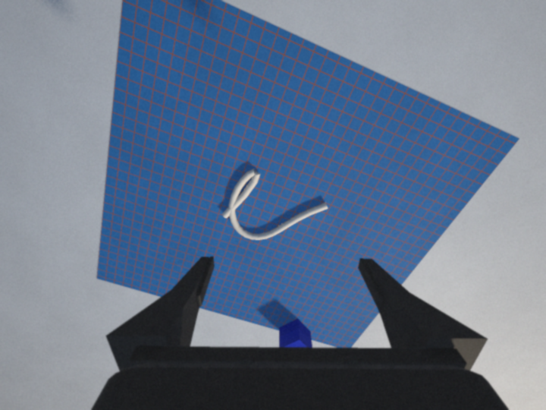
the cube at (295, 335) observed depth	30 cm
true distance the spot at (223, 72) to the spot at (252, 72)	2.3 cm
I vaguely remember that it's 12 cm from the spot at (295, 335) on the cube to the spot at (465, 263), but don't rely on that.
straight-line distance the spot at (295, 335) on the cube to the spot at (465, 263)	21.1 cm
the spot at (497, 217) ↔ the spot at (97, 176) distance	40.2 cm
